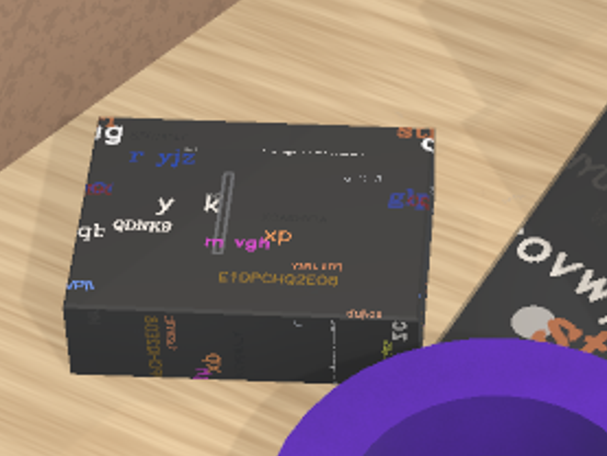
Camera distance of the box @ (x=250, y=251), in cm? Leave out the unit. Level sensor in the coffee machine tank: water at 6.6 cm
86.6
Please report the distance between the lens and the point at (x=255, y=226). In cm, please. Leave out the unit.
87.3
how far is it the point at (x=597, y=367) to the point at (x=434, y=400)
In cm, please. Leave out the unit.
4.3
